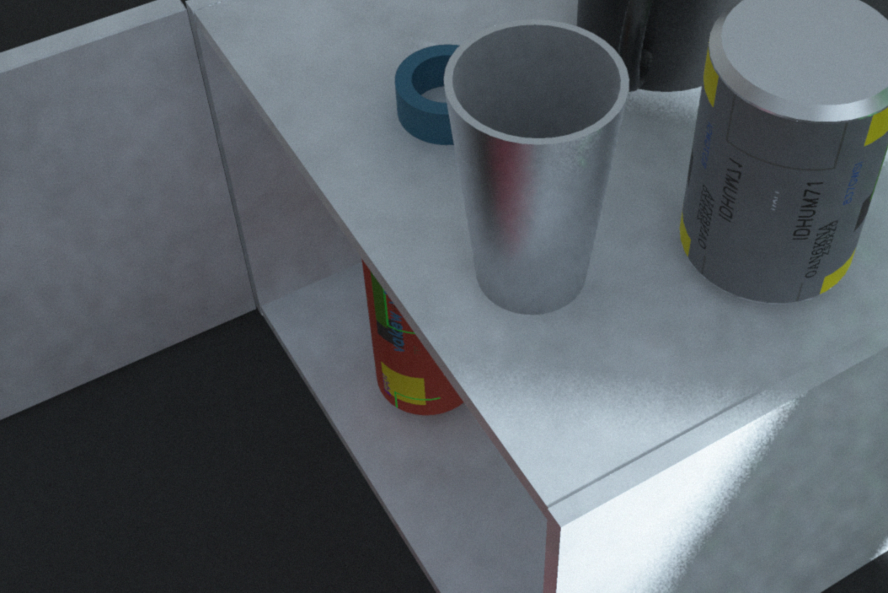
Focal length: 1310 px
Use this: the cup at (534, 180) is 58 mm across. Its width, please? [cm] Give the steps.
Physical size = 5.8 cm (given)
So the width is 5.8 cm.
